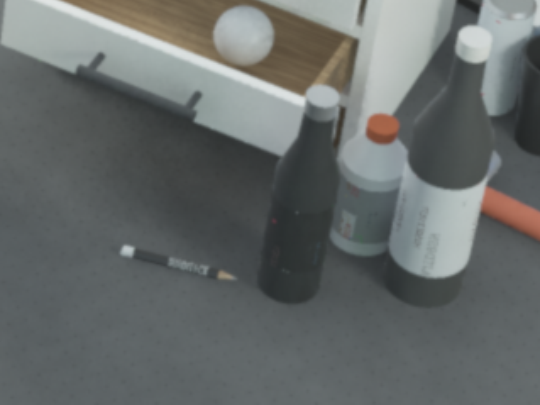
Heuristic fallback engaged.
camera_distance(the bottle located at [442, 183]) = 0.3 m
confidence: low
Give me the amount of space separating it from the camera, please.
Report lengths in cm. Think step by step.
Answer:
Real span ≈ 7.4 cm
Opposite edges: (406, 158), (486, 175)
Span in pixels = √((486 − 406)² + (175 − 158)²) = 82 px
Focal length ≈ 3490 px
Distance from the camera = focal length × real span ÷ span in pixels = 3490 × 7.4 ÷ 82 = 315.0 cm
